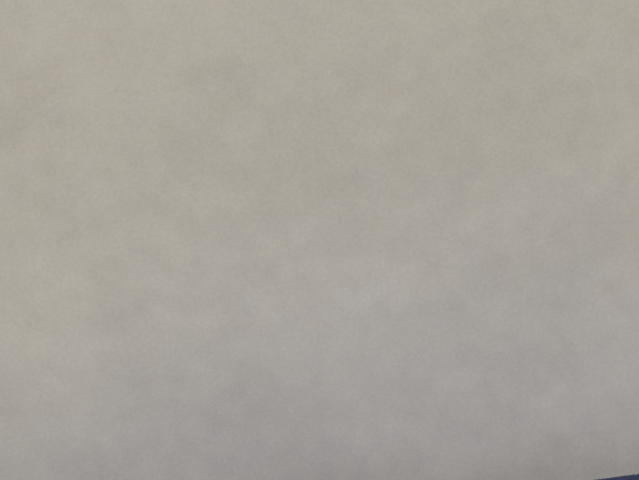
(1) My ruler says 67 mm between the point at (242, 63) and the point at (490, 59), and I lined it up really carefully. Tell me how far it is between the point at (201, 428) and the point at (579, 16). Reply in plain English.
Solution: A straight line from the point at (201, 428) to the point at (579, 16) would be 170 mm long.
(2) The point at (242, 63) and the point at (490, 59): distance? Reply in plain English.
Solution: Straight-line distance, the point at (242, 63) to the point at (490, 59): 67 mm.
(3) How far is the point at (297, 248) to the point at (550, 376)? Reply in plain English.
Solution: Measured in 3D, the distance from the point at (297, 248) to the point at (550, 376) is 95 mm.
